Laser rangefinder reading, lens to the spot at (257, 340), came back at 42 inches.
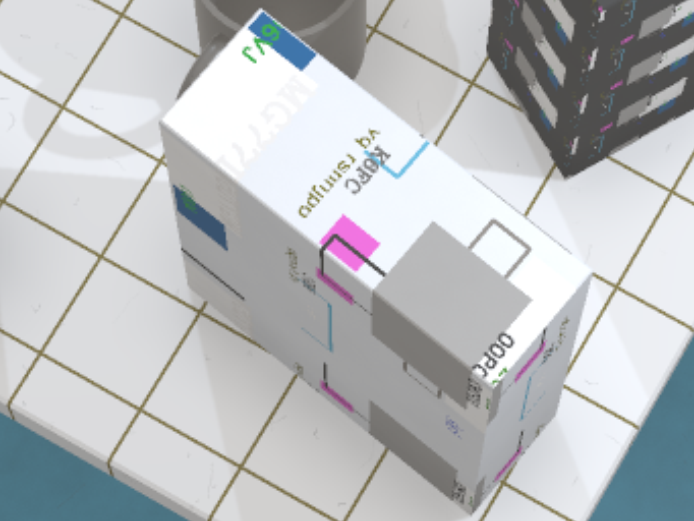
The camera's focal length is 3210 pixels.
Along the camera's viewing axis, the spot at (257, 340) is 42 inches out.
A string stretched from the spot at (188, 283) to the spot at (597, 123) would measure 5.8 inches.
